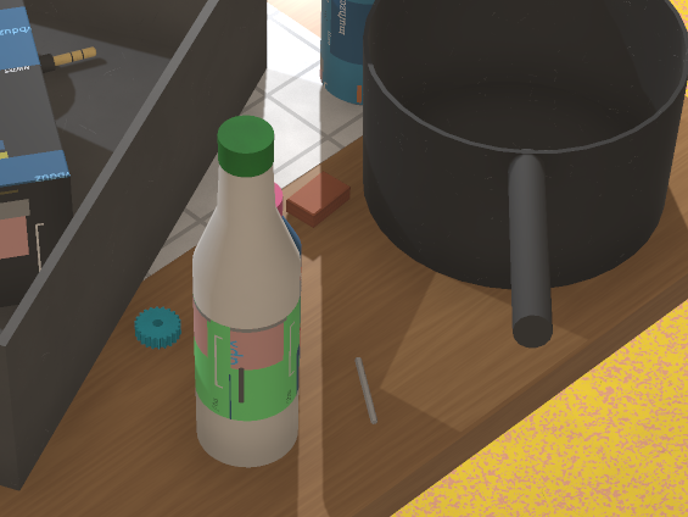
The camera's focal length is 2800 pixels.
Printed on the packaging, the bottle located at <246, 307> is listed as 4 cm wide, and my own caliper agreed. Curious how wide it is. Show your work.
Actual size = 4.0 cm (given)
Answer: 4.0 cm
